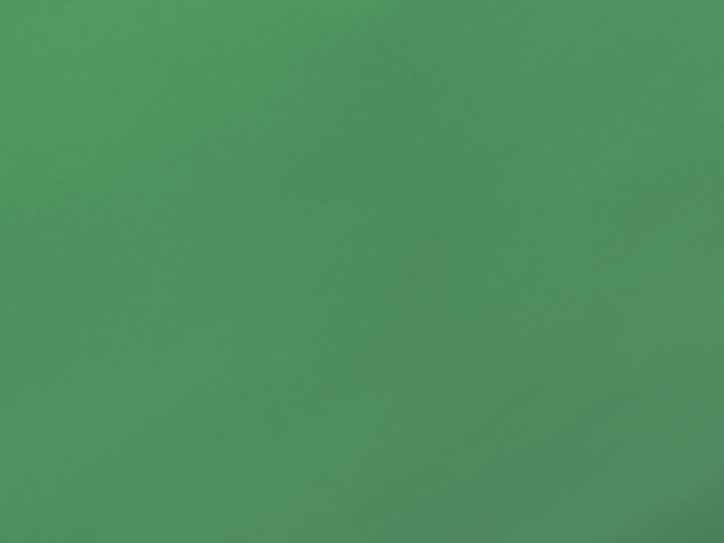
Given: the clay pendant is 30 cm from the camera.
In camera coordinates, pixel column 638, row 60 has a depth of 26.7 cm.
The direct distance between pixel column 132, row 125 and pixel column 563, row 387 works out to 10.8 cm.
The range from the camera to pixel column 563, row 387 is 32.7 cm.
